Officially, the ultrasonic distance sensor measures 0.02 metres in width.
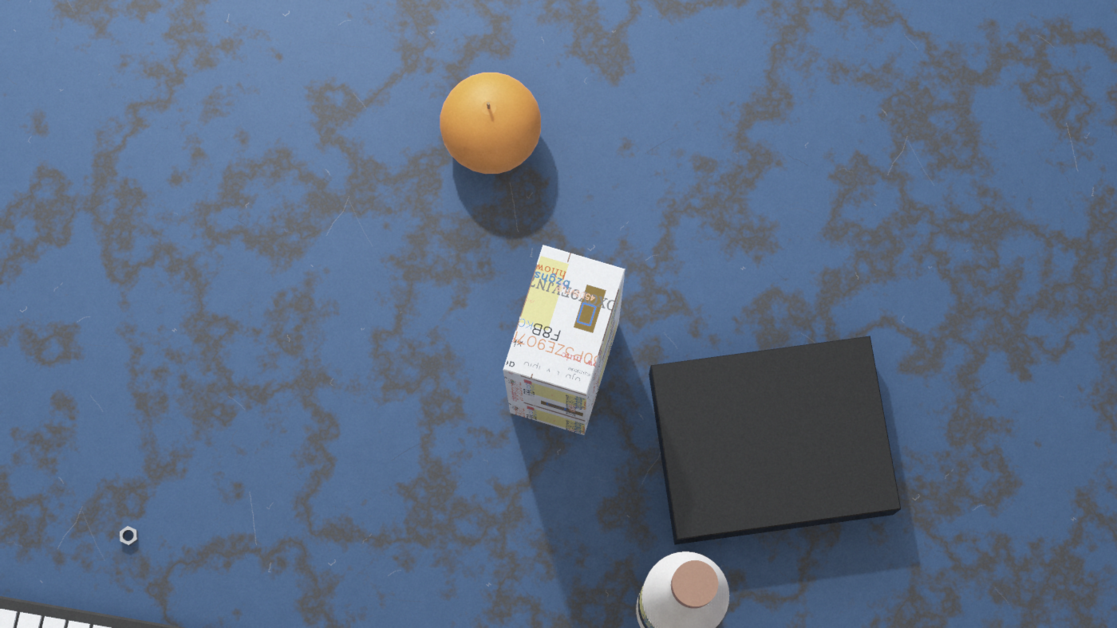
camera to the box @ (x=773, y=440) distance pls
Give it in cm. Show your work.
Physical size ≈ 17.4 cm
Edge pixels: (660, 455), (885, 424)
Size in pixels = √((885 - 660)² + (455 - 424)²) = 227 px
Focal length ≈ 1880 px
Depth = focal length · physical size / size in pixels = 1880 · 17.4 / 227 = 144.1 cm
